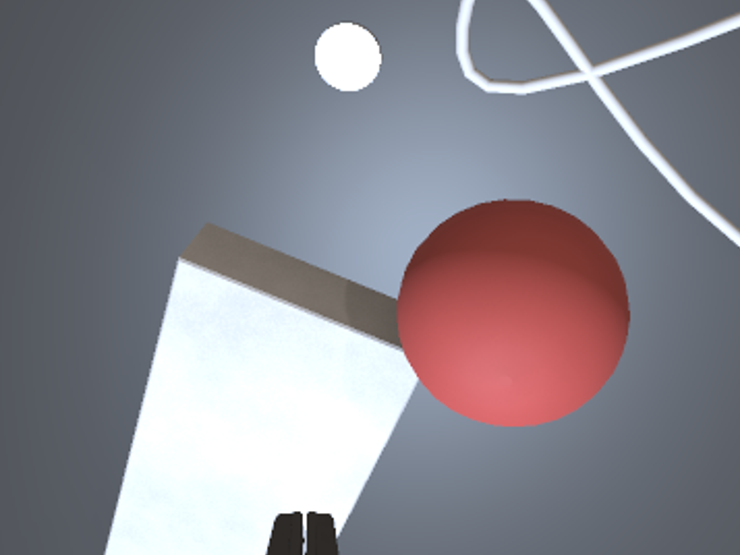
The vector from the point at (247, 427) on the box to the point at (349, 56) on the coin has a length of 136 mm.
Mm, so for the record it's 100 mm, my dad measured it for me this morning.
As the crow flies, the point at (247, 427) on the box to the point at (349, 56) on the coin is 100 mm.
